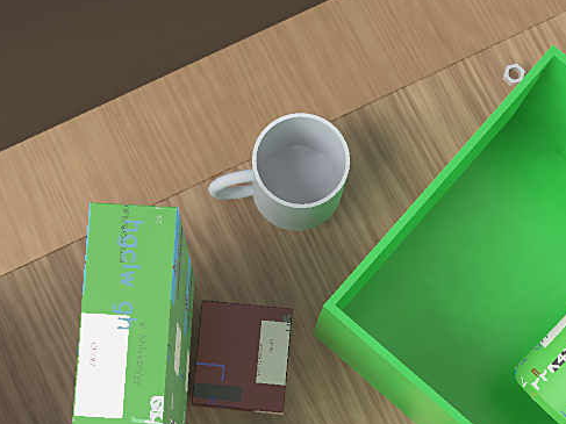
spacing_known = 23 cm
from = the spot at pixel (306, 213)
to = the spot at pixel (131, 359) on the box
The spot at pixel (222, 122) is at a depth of 152 cm.
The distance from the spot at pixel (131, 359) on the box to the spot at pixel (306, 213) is 23 cm.
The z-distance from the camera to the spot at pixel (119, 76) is 146 cm.
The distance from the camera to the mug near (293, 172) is 97 cm.
